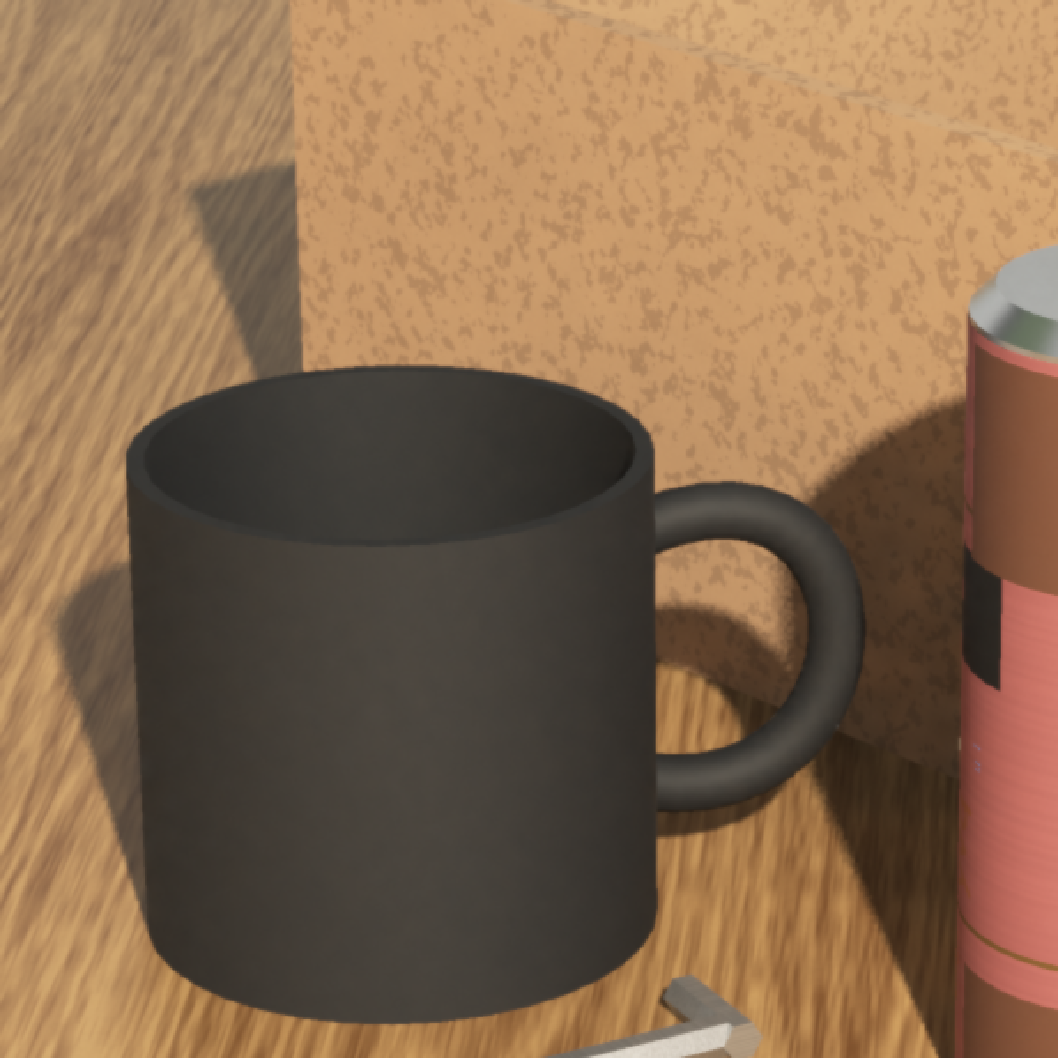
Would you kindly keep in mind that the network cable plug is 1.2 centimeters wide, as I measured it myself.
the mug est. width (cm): 12.2
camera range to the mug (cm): 83.6
